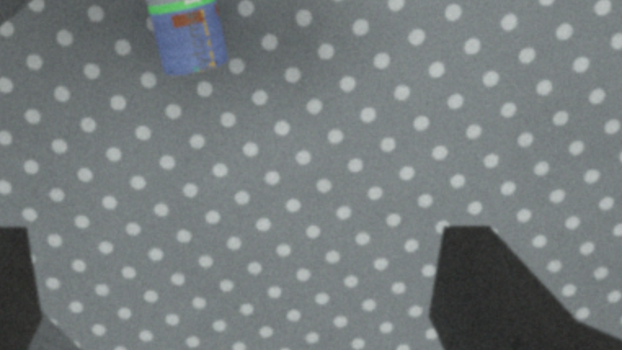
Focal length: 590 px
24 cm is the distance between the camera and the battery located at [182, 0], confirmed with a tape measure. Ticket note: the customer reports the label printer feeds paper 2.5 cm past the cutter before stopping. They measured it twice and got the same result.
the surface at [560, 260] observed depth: 34.5 cm
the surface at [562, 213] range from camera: 33.3 cm
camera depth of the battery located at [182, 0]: 24 cm
